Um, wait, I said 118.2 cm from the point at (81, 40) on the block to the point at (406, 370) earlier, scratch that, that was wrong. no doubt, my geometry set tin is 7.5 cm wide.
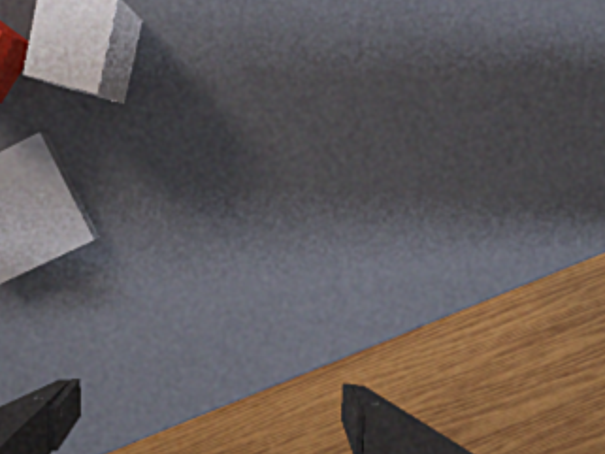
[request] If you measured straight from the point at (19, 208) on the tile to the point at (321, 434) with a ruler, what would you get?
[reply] Close to 97.6 cm.
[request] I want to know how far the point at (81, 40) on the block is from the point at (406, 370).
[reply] Somewhere around 99.8 cm.
